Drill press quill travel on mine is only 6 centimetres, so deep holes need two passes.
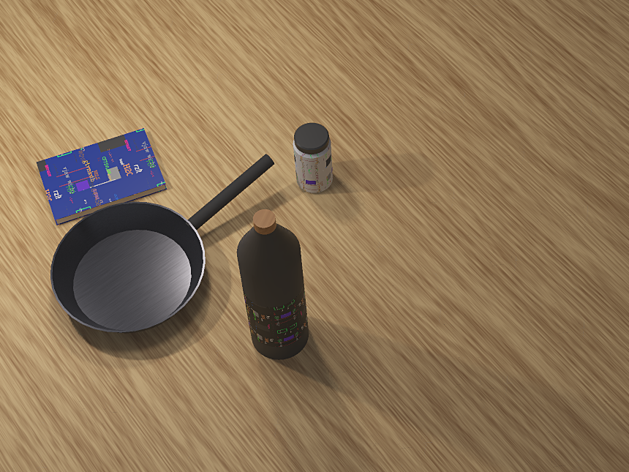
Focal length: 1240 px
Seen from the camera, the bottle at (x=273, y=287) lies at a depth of 171 centimetres.
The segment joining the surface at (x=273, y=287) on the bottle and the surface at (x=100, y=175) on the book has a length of 50 centimetres.
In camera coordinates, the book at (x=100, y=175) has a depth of 207 centimetres.
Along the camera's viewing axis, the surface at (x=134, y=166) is 208 centimetres out.
